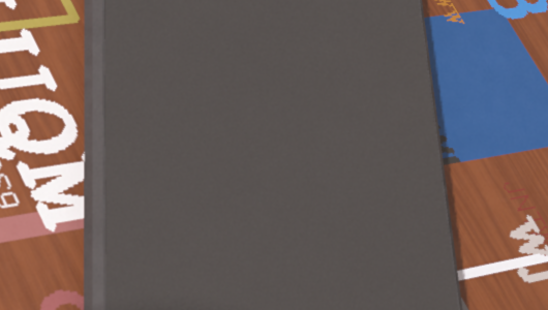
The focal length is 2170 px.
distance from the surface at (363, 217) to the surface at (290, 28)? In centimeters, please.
4.9
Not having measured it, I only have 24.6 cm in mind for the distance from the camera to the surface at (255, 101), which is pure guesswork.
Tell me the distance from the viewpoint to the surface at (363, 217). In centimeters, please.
43.2
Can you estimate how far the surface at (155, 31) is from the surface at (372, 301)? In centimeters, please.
7.2
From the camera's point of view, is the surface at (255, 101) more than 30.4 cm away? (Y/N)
Y
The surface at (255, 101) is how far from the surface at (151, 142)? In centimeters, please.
2.8
